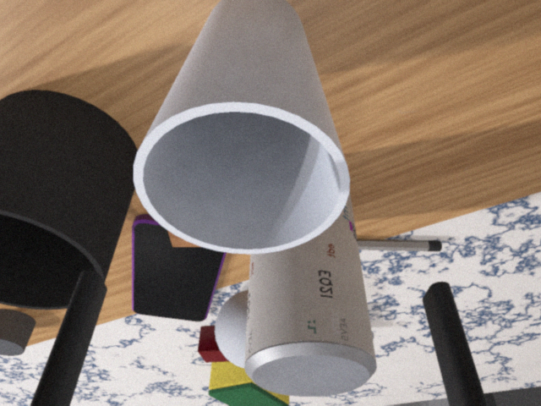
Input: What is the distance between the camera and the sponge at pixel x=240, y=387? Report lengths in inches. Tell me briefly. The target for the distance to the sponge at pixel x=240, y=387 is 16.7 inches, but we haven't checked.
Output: Looks like 18.5 inches.
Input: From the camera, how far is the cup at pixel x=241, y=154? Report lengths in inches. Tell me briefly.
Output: It's roughly 7.4 inches from the lens.
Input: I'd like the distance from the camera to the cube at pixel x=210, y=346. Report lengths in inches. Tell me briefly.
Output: Roughly 16.7 inches from the viewpoint.
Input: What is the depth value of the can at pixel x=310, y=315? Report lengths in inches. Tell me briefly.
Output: I'd say 7.6 inches.
